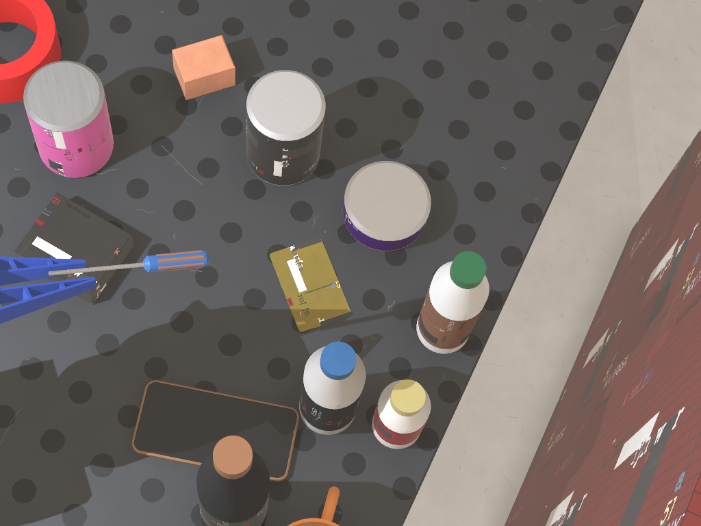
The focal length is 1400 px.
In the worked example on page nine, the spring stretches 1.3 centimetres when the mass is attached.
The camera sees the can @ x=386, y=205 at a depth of 135.9 centimetres.
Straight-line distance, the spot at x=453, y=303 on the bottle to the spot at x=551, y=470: 52.8 centimetres.
